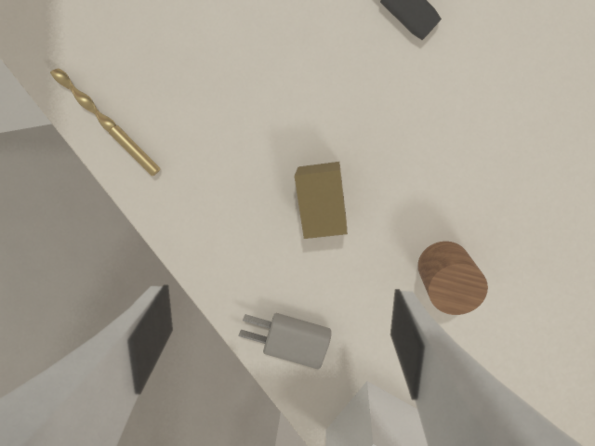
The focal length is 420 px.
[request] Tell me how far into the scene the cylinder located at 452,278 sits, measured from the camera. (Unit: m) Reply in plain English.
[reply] Roughly 0.235 m from the viewpoint.
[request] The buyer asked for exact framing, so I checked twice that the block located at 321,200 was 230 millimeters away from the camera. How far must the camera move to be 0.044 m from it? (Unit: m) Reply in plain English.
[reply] Going by the figure you gave, it's 0.186 m.
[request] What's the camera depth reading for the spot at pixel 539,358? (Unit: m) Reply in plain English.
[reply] 0.278 m from the camera.
